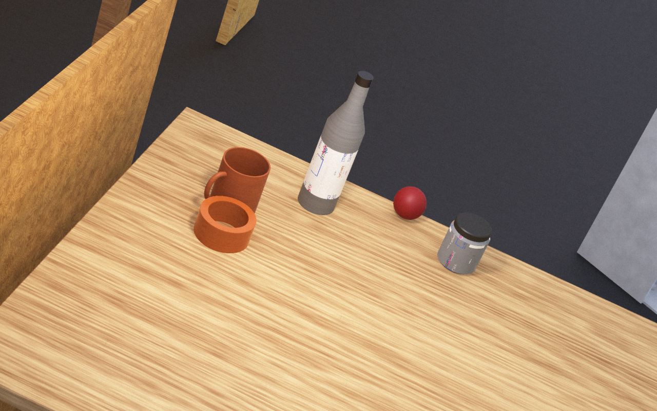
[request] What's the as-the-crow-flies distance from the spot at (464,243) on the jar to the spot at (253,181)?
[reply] Approx. 0.42 metres.
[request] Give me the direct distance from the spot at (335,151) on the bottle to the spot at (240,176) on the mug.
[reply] Approx. 0.19 metres.
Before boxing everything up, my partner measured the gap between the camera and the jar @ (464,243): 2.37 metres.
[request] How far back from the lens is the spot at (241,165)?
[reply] Approx. 2.37 metres.
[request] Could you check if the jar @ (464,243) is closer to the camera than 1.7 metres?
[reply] No.
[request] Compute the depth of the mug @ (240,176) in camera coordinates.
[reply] Approx. 2.28 metres.
